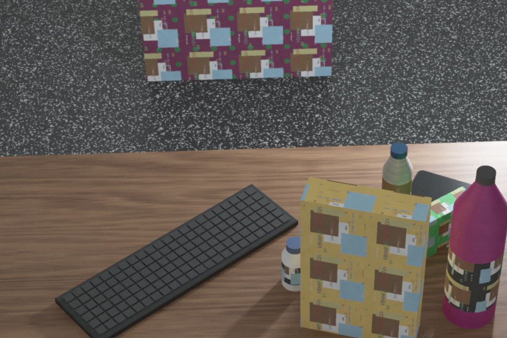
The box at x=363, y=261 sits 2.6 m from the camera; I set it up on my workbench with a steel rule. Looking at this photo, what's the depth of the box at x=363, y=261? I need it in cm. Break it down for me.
Depth ≈ 260.0 cm (as stated)
So the depth is 260.0 cm.
